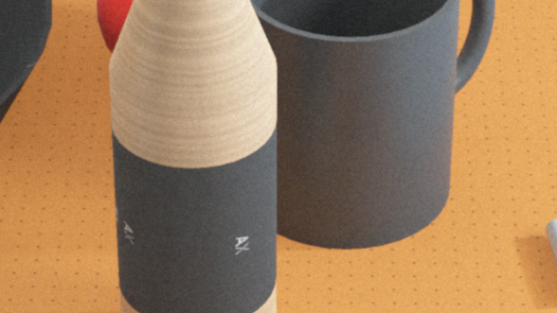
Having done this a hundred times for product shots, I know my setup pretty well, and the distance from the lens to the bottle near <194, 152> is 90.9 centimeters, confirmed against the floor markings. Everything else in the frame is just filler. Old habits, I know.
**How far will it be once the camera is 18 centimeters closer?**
That comes to 72.9 centimeters.

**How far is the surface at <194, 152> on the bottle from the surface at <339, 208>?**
I get 15 centimeters.

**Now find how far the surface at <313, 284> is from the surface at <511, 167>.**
Straight line: 11.6 centimeters.

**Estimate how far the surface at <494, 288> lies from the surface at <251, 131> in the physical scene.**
Straight line: 17 centimeters.

